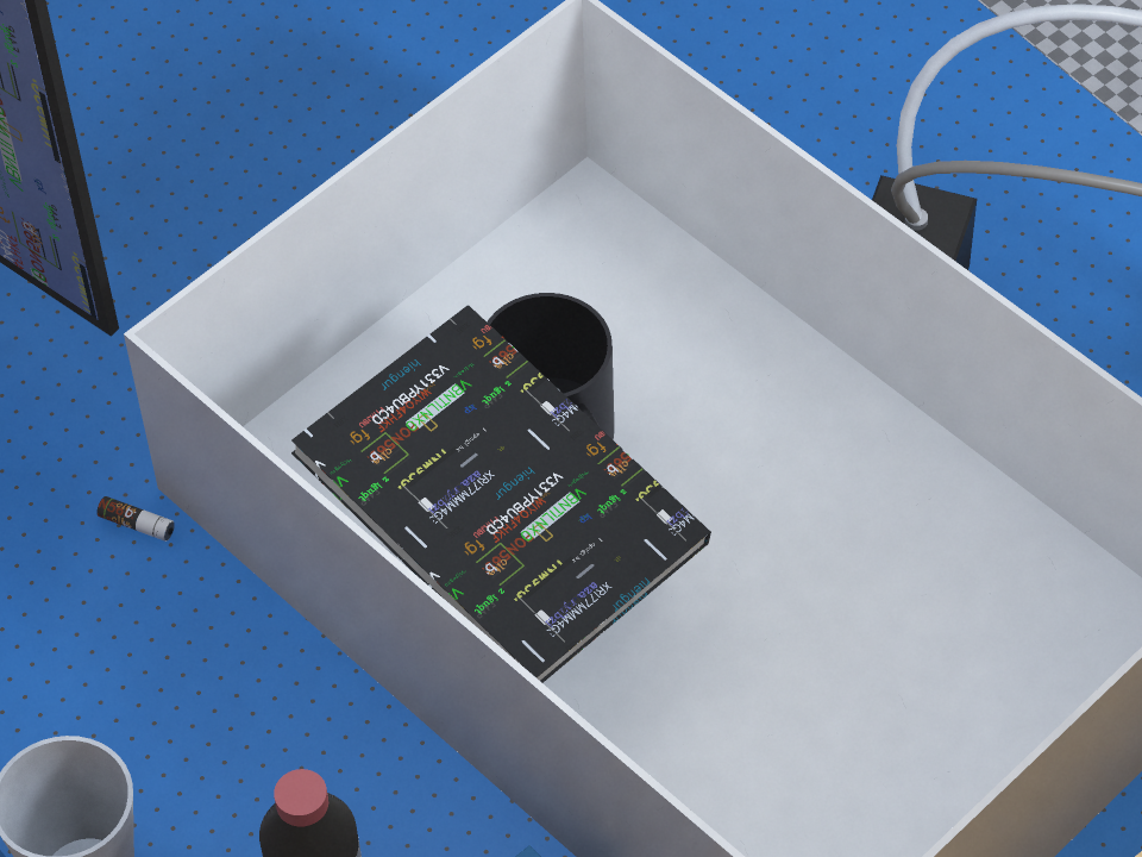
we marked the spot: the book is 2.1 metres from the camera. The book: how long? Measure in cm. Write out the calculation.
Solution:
Depth = 210.0 cm, as given
Opposite edges: (374, 376), (626, 611)
Apparent size = √((626 − 374)² + (611 − 376)²) = 345 px
Focal length ≈ 3400 px
Actual size = depth × apparent size ÷ focal length = 210.0 × 345 ÷ 3400 = 21.3 cm
